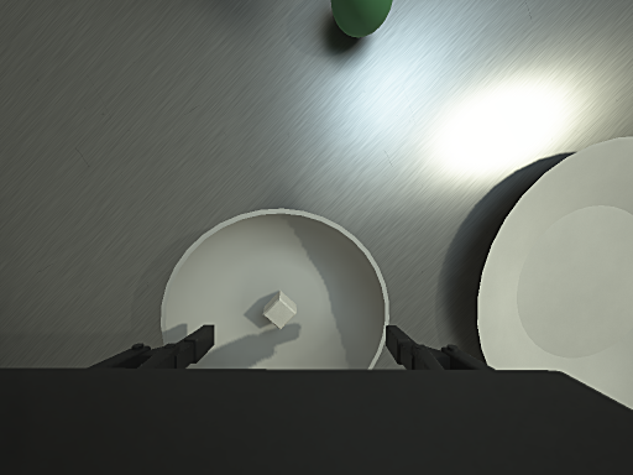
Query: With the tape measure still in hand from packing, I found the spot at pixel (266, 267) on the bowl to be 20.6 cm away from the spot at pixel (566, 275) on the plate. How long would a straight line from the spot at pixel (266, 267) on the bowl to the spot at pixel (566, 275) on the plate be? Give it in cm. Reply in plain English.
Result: Straight line: 20.6 cm.
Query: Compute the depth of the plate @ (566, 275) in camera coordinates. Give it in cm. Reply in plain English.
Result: 17 cm.
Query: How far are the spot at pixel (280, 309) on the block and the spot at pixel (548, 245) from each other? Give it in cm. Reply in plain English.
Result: Straight line: 18.3 cm.
